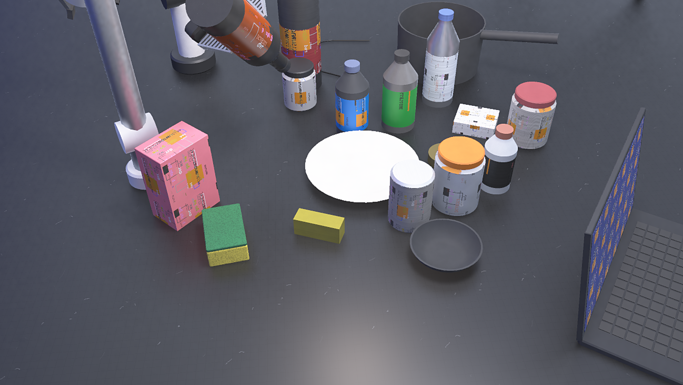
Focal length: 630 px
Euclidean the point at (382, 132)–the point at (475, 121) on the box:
19.3 centimeters.
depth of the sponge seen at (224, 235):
103 centimeters.
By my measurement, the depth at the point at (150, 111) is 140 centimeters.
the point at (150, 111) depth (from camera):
140 centimeters.
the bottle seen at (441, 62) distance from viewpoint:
132.5 centimeters.
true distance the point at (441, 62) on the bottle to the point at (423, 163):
34.5 centimeters.
